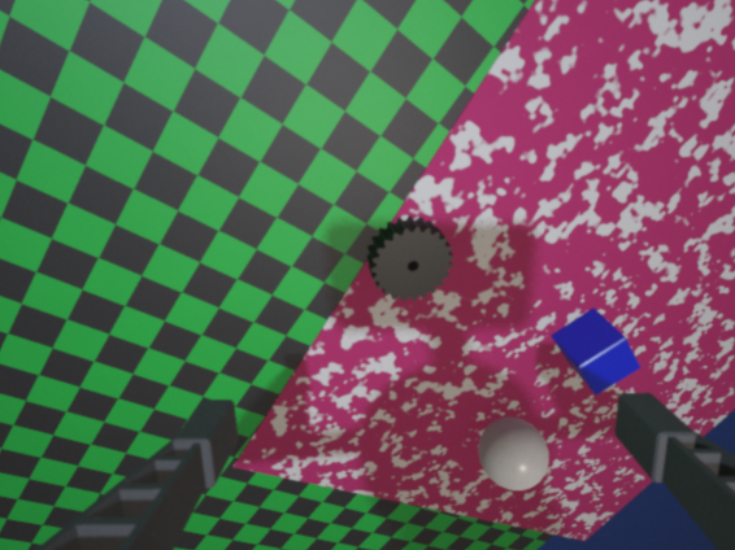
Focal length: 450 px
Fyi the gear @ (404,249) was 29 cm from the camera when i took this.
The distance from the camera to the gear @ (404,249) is 29 cm.
